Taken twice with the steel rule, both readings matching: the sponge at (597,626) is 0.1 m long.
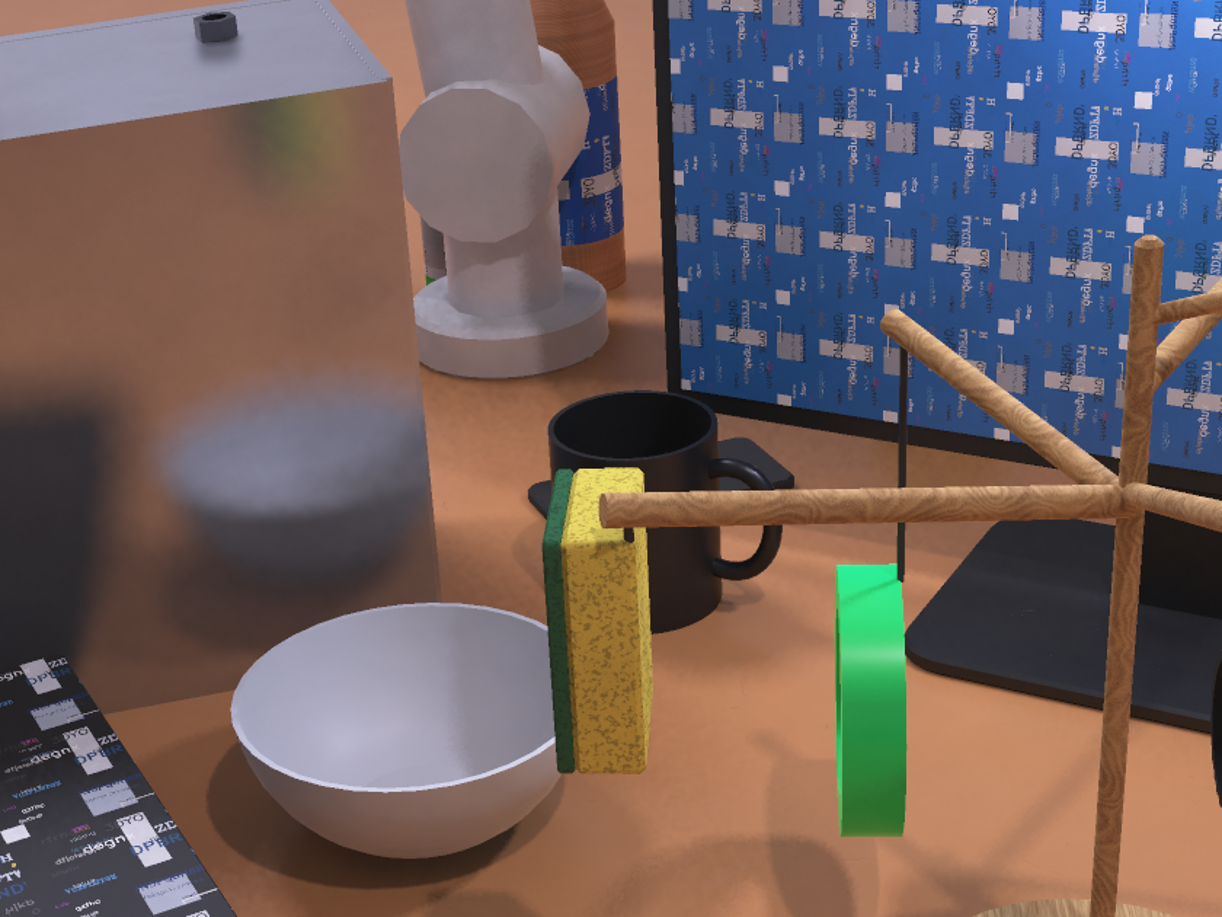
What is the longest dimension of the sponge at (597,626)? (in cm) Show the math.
Physical size = 10.0 cm (from the question)
No estimate is needed, so the answer is 10.0 cm.
